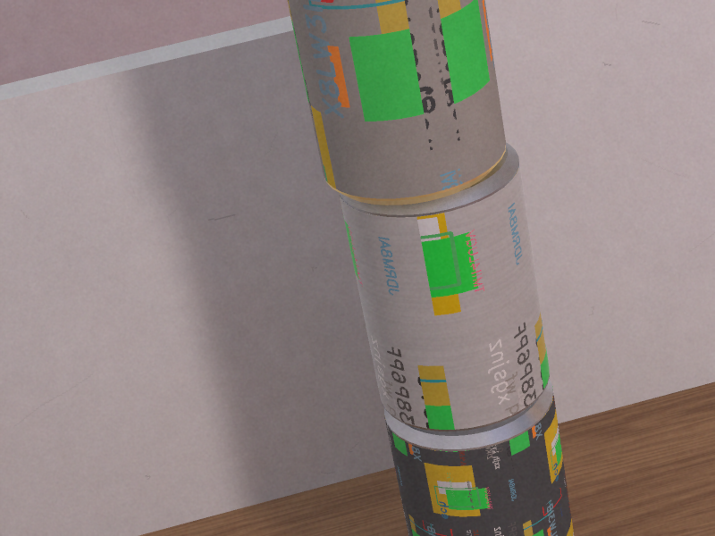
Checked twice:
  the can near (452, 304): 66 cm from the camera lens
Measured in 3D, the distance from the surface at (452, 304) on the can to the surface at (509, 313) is 2.7 cm.
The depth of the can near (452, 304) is 66 cm.
